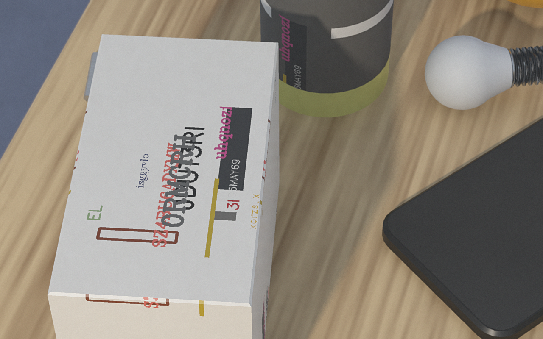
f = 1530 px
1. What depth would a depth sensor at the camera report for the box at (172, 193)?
About 517mm.
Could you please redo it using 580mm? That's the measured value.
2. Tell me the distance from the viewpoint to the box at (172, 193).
580mm.
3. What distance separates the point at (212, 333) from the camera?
About 562mm.
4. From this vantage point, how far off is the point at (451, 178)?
About 691mm.
